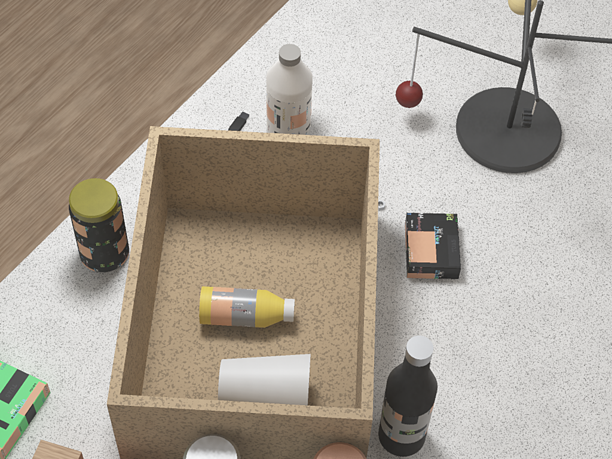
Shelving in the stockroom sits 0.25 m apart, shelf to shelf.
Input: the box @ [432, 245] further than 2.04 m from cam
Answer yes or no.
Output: No
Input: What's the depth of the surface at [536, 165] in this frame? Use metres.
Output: 1.81
